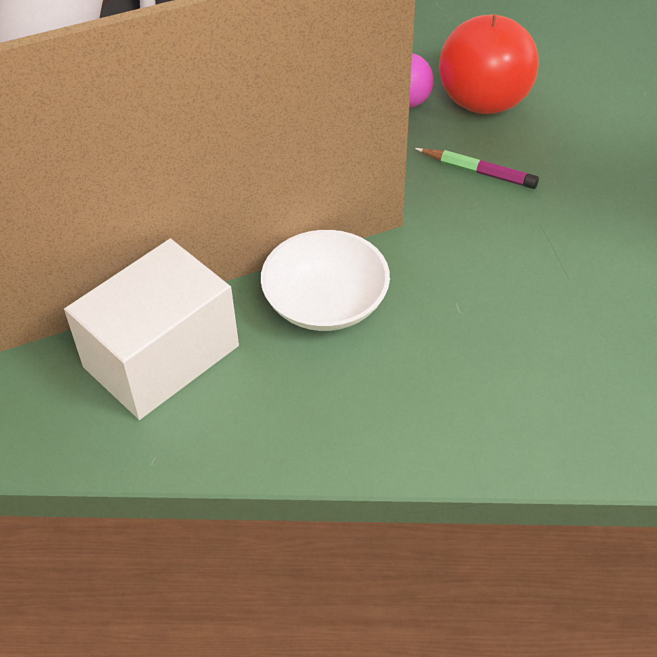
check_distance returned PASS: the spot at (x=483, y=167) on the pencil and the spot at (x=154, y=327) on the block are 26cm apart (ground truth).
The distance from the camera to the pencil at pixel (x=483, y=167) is 68cm.
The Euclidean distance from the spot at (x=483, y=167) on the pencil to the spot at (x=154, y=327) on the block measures 26cm.
